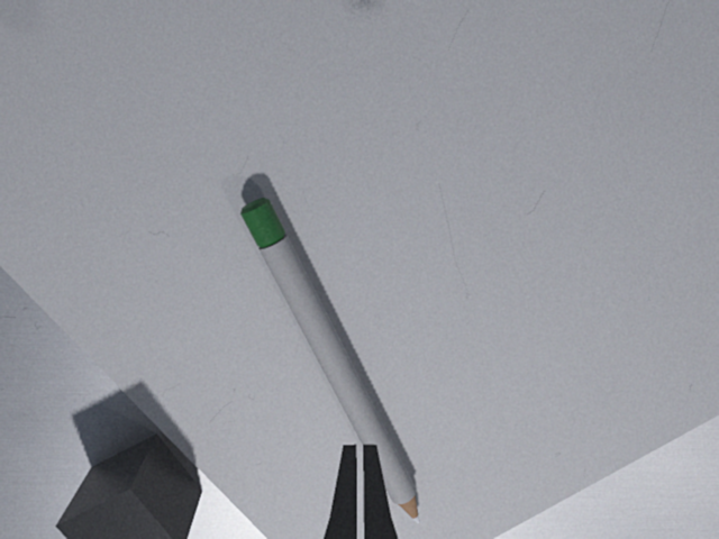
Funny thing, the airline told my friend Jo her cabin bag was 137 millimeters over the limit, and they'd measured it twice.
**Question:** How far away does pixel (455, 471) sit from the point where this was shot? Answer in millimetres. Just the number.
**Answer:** 204

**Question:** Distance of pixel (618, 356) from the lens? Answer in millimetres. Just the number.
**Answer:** 191

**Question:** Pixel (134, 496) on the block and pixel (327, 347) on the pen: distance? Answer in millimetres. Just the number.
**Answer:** 69

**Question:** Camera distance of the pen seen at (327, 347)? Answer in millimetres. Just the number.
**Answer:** 177

